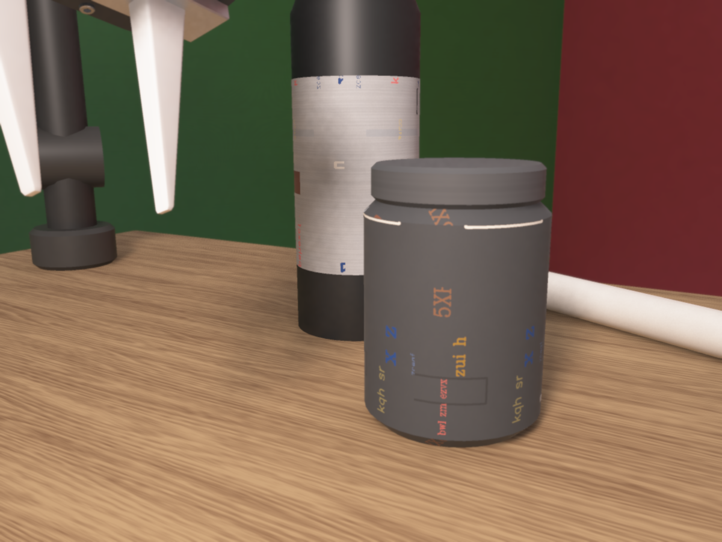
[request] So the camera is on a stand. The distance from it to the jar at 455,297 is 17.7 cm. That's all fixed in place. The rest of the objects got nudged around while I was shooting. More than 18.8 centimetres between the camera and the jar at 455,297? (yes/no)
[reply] No.
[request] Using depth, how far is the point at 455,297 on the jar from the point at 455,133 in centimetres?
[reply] 219.8
